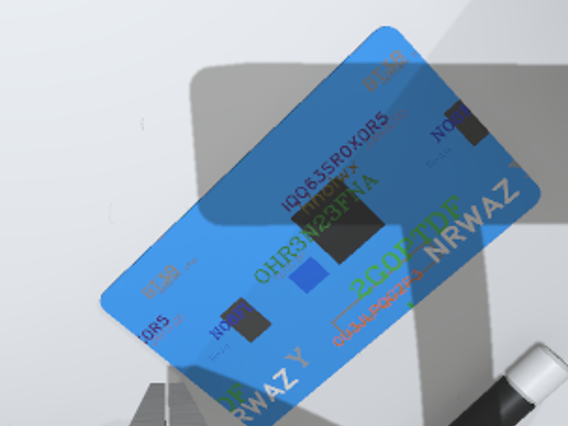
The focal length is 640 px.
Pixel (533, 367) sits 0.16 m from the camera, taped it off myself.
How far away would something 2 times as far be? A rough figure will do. 0.32 m.
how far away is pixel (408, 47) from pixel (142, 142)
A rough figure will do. Approximately 0.06 m.
